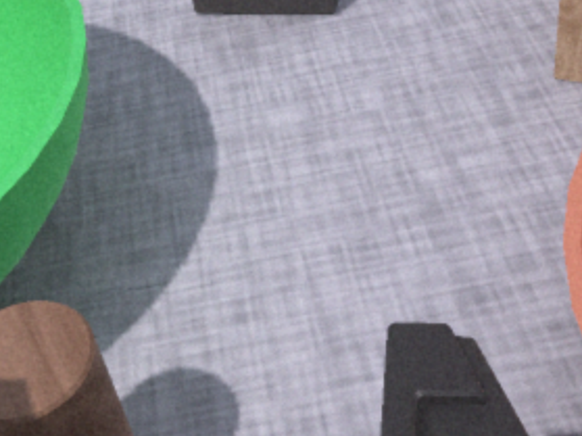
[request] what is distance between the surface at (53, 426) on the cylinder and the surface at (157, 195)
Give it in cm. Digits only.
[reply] 10
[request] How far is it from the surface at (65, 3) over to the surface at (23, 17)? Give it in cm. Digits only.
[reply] 3
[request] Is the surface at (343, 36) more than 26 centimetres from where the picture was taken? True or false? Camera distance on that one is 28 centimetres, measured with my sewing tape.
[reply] true
